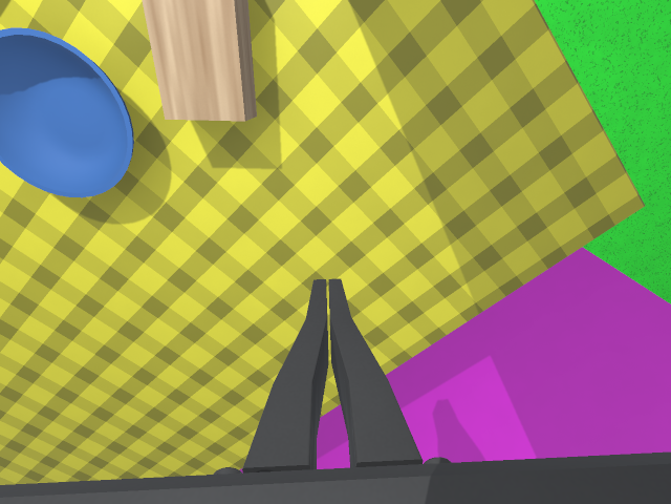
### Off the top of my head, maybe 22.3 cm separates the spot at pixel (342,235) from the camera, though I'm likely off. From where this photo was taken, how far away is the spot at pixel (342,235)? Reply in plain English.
The camera is 25.2 cm from the spot at pixel (342,235).

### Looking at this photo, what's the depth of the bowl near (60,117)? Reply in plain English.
The depth is 21 cm.

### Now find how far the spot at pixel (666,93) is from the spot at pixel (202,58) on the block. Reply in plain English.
~148.7 cm

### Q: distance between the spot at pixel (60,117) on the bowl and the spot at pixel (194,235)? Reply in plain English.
I'd say 10.7 cm.

